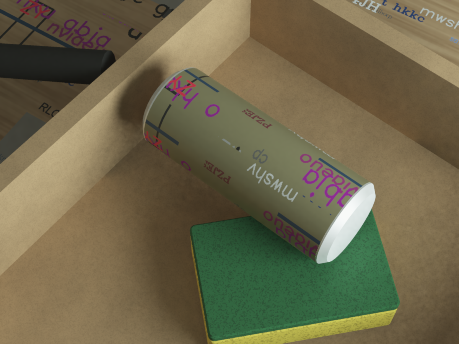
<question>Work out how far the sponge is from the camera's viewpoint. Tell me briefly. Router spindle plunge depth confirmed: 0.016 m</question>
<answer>I'd estimate 0.463 m.</answer>
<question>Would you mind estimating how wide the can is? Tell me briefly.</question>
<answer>I'd put it at 0.052 m.</answer>
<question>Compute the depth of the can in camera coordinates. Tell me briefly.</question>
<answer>0.445 m.</answer>
